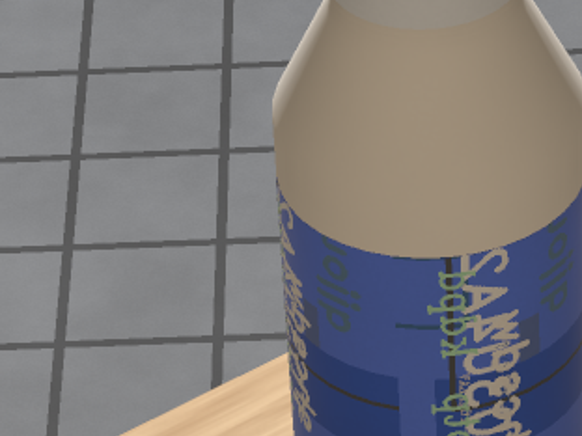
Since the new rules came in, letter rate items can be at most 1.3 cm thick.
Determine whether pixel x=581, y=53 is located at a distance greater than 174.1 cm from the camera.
nope
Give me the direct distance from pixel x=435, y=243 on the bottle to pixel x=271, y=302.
roughly 60.9 cm
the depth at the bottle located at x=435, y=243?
roughly 56.3 cm
